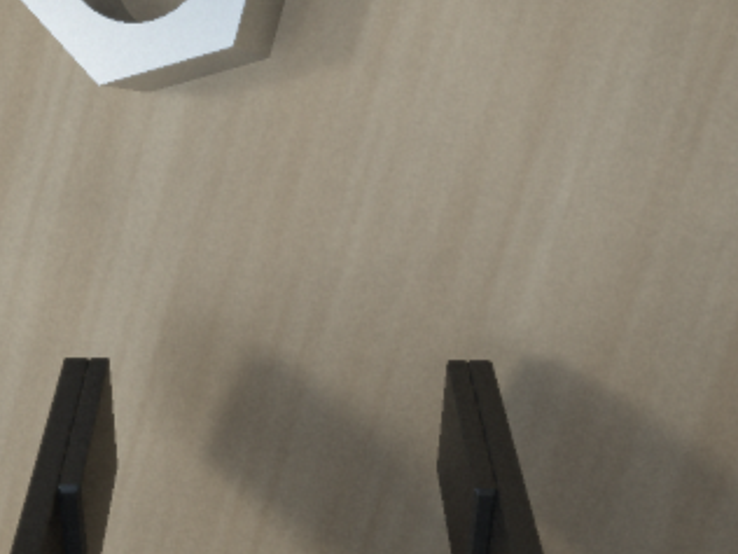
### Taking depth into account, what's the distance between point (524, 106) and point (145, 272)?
2.3 inches.

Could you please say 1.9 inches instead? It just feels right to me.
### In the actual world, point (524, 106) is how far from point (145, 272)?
2.3 inches.

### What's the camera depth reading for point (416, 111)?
6.1 inches.

